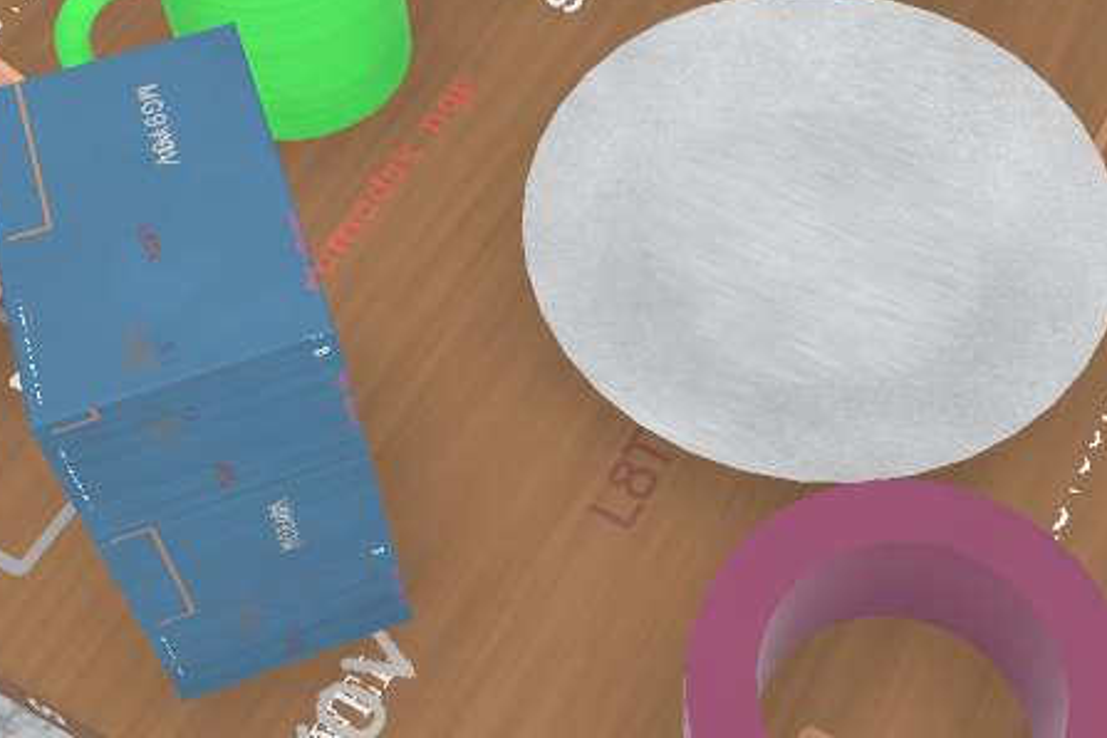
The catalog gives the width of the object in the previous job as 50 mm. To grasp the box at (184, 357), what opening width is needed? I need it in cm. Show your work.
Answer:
Distance ≈ 38.0 cm
Edge pixels: (28, 411), (333, 327)
Apparent size = √((333 − 28)² + (411 − 327)²) = 316 px
Focal length ≈ 1840 px
True size = distance × apparent size ÷ focal length = 38.0 × 316 ÷ 1840 = 6.5 cm
